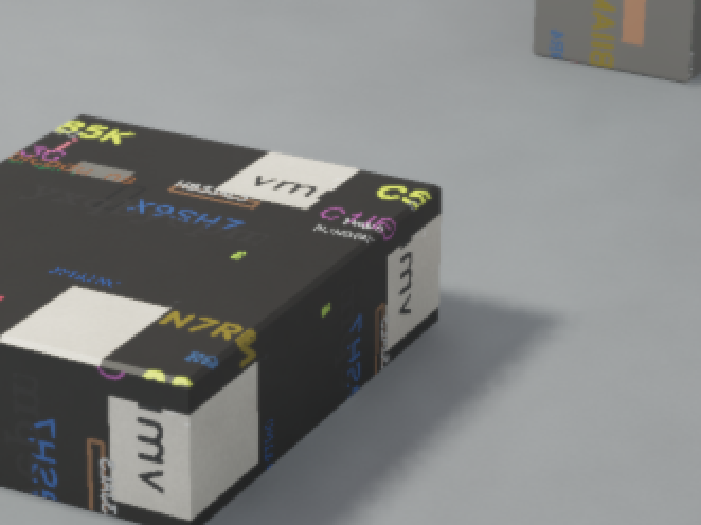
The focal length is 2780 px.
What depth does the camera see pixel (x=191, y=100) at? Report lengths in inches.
22.8 inches
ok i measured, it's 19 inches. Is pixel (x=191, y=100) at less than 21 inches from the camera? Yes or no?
yes
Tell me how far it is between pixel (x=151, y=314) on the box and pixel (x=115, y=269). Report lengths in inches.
0.6 inches
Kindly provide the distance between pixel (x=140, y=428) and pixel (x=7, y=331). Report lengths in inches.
0.9 inches
